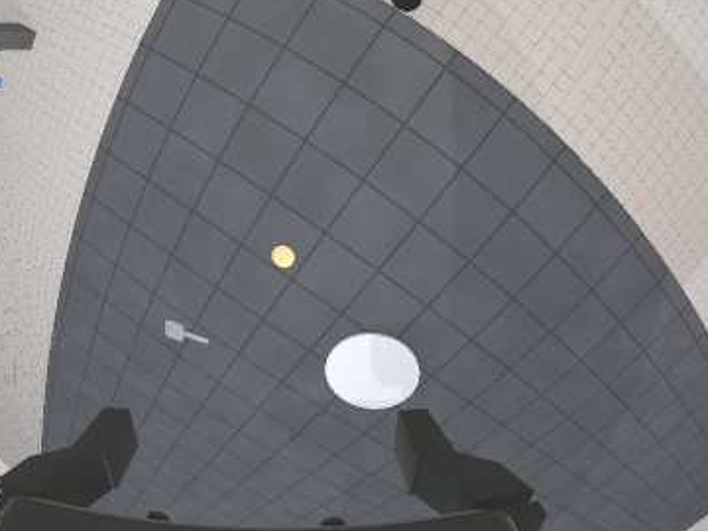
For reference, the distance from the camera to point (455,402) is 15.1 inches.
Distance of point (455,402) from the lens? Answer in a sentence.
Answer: Relative to the camera, point (455,402) sits at a depth of 15.1 inches.
